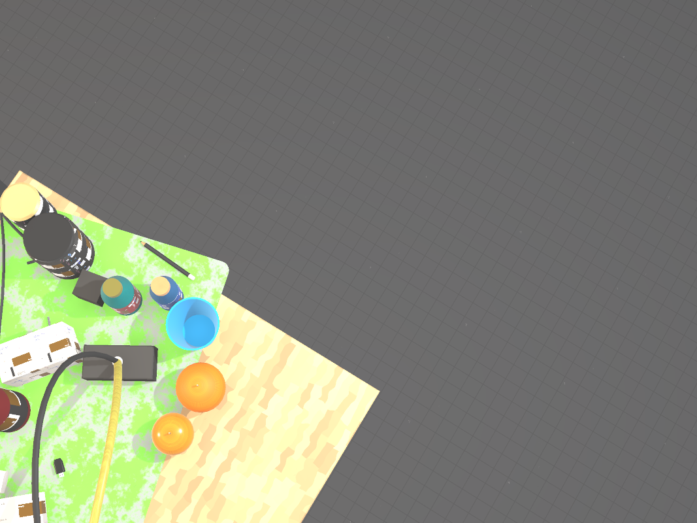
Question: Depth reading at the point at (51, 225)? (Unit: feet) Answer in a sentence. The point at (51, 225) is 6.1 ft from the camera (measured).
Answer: The point at (51, 225) sits 6.1 ft from the camera.

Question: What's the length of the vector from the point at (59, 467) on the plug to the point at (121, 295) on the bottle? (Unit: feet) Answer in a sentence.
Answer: From the point at (59, 467) on the plug to the point at (121, 295) on the bottle it is 1.2 ft.

